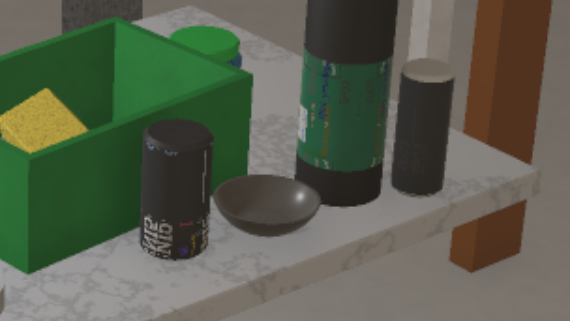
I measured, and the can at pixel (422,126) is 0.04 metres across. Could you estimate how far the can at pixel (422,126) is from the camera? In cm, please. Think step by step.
True size = 4.0 cm, as given
Endpoints: (397, 125), (449, 130)
Size in the image = √((449 − 397)² + (130 − 125)²) = 52 px
Focal length ≈ 2040 px
Depth = focal length × true size / size in the image = 2040 × 4.0 / 52 = 156.9 cm
